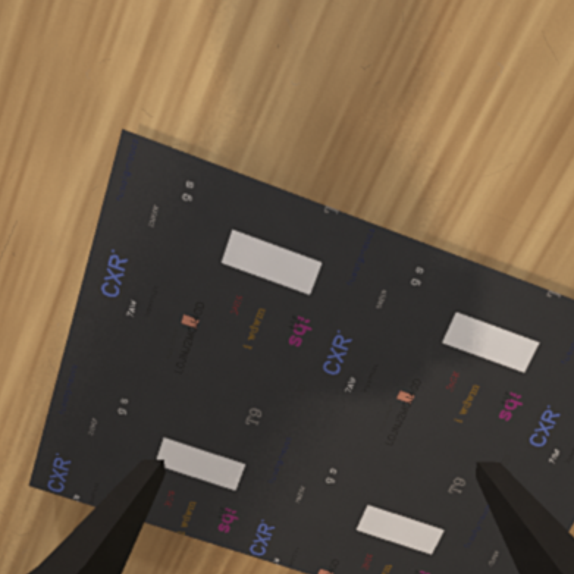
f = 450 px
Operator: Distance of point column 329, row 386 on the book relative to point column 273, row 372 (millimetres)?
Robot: approx 20 mm
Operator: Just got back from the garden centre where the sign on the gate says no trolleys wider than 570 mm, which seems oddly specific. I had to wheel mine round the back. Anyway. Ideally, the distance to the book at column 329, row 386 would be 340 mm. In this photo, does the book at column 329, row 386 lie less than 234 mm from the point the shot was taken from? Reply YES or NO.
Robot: YES
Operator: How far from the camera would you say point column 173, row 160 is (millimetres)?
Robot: 142 mm.
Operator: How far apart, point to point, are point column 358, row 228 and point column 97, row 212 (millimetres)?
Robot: It's about 93 mm.
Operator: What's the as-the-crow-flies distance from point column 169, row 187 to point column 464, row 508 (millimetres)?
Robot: Roughly 155 mm.
